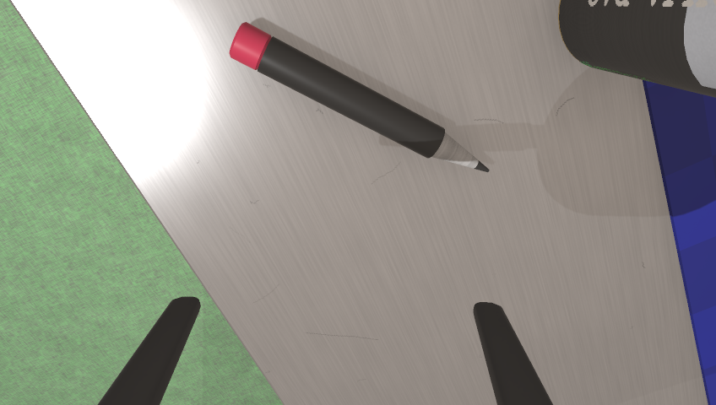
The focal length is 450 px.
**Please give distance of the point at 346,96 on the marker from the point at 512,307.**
~0.156 metres.

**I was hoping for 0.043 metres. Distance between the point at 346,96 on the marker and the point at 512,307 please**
~0.156 metres.

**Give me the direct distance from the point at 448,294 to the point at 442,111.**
~0.103 metres.

